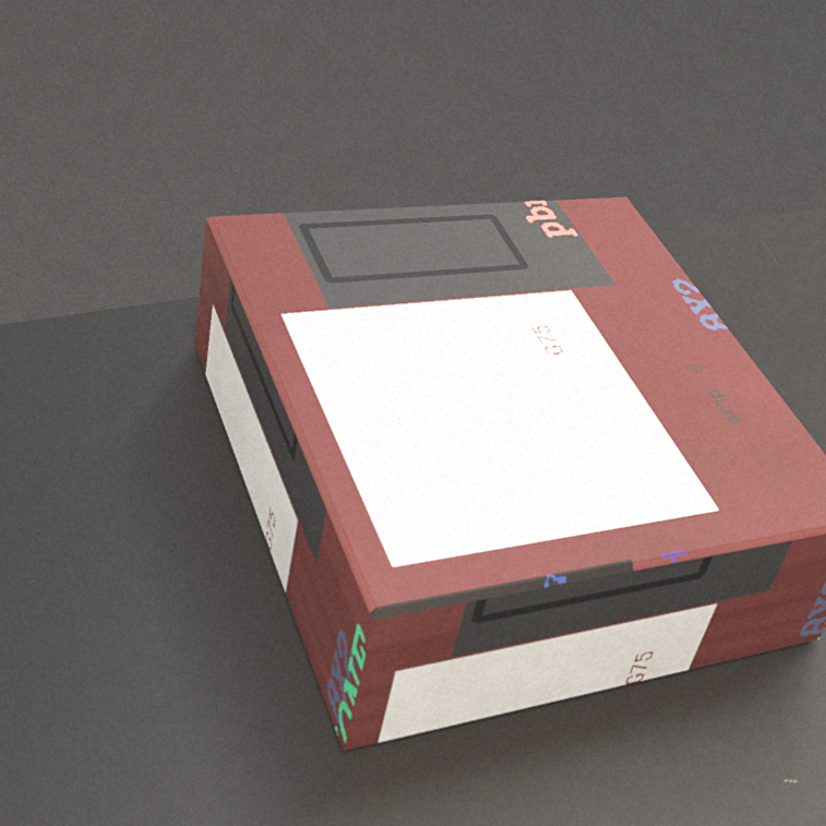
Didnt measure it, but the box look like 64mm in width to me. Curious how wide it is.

Approx. 80mm

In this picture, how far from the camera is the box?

Approx. 190mm

